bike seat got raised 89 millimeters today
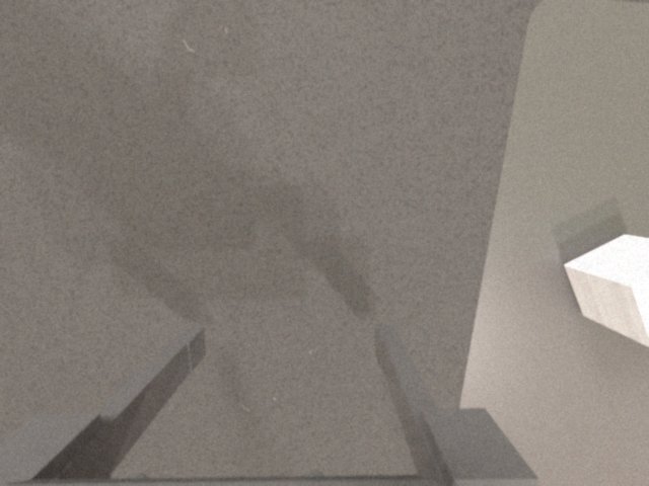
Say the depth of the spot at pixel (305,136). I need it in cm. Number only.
13.9
